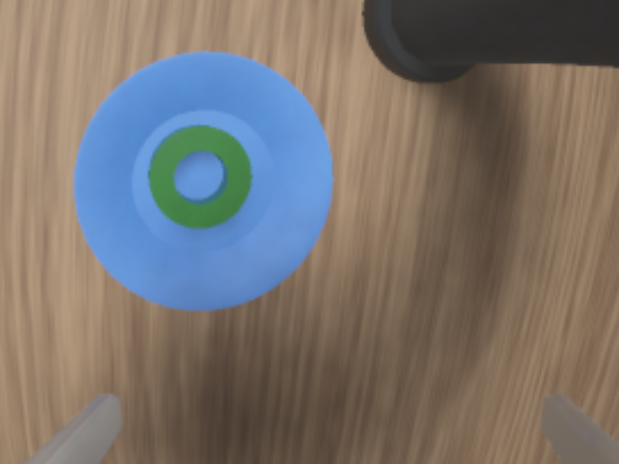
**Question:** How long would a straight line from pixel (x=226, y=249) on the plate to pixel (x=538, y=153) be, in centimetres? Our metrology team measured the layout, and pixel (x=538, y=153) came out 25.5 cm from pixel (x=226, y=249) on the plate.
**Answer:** 25.5

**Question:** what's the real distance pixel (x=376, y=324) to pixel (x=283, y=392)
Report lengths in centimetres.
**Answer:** 8.6

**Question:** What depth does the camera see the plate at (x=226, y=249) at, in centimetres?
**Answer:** 36.2

